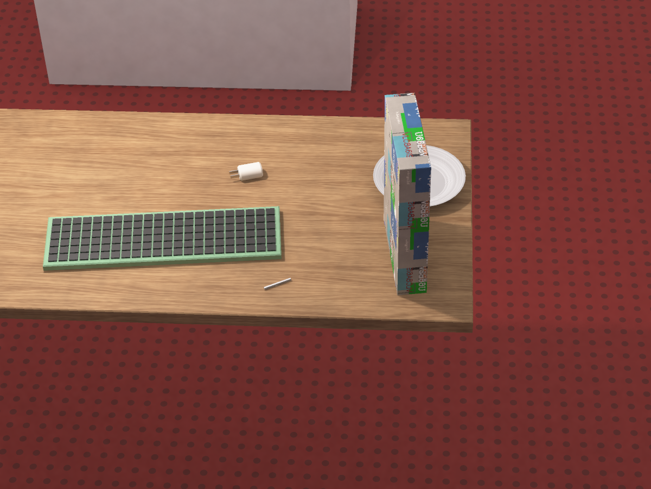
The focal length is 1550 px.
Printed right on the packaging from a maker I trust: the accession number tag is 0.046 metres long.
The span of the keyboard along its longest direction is 0.43 metres.
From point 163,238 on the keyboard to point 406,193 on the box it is 0.52 metres.
